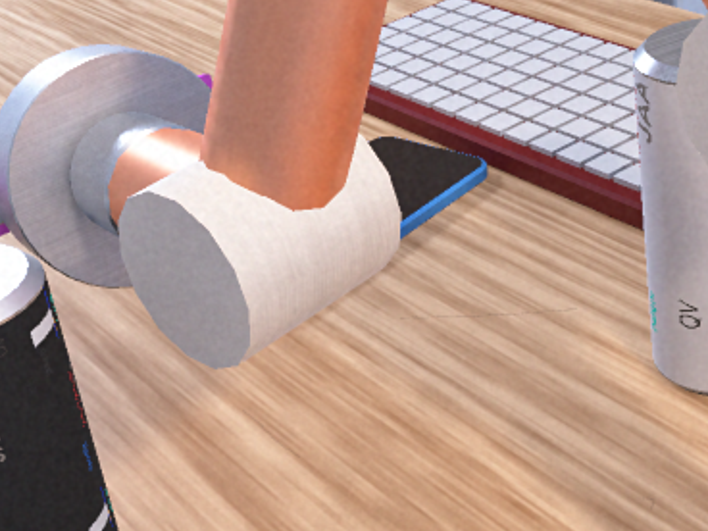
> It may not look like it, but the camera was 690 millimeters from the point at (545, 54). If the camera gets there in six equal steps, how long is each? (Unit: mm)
115 millimeters
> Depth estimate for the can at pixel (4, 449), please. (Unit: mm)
approximately 372 millimeters
